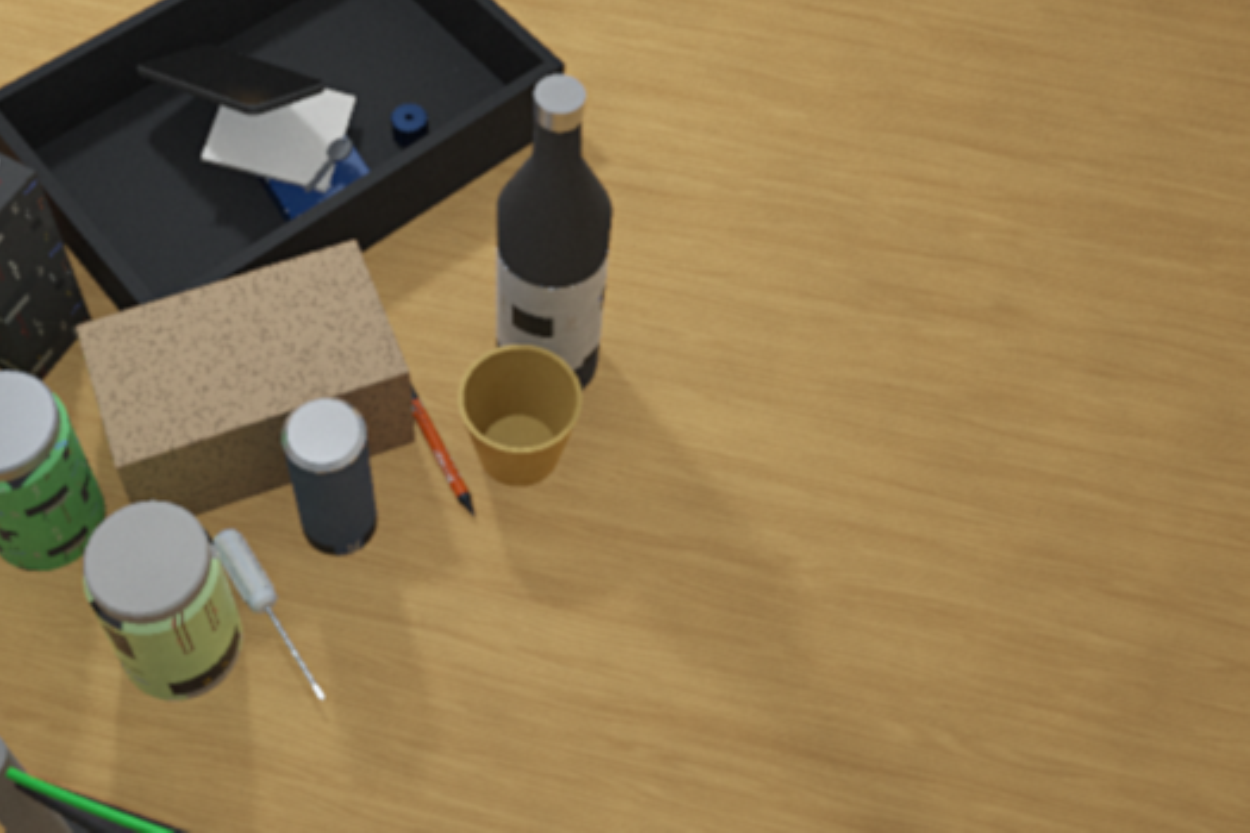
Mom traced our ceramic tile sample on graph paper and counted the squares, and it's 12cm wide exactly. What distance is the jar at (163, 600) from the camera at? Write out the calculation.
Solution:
Physical size ≈ 7.6 cm
Opposite edges: (105, 630), (222, 571)
Size in the image = √((222 - 105)² + (630 - 571)²) = 131 px
Focal length ≈ 1630 px
Distance = focal length · physical size / size in the image = 1630 · 7.6 / 131 = 94.6 cm
